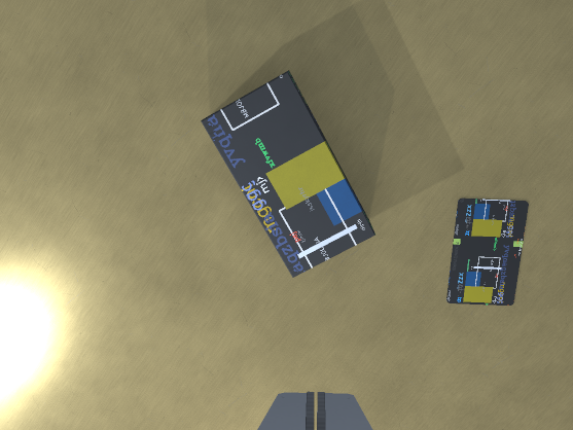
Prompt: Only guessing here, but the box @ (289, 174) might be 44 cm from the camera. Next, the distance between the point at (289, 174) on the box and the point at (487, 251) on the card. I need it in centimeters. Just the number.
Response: 17.3

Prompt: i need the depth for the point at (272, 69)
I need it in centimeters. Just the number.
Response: 42.9

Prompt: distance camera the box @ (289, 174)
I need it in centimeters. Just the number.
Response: 40.4

